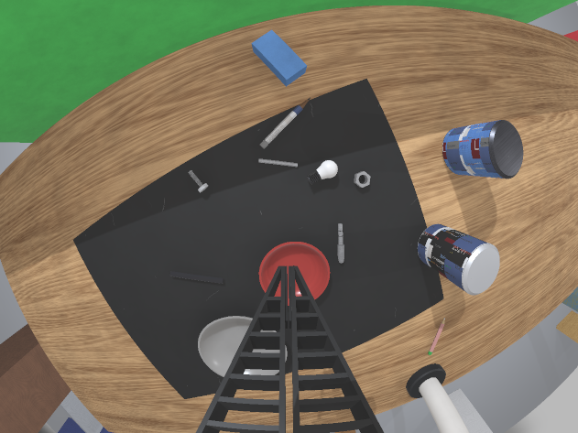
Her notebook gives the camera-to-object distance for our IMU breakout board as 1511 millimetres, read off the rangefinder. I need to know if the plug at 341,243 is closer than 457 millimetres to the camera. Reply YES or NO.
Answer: YES
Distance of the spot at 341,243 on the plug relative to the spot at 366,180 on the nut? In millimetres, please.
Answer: 92 millimetres
